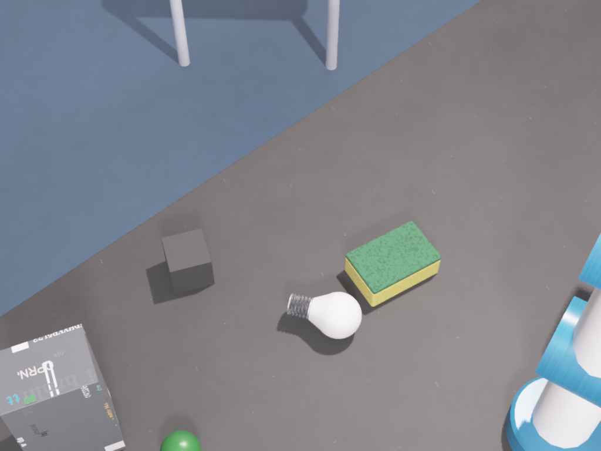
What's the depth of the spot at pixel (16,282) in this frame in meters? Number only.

1.988

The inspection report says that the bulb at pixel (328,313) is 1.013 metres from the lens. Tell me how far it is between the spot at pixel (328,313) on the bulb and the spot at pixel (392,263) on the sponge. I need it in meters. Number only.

0.106

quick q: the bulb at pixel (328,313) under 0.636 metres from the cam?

no

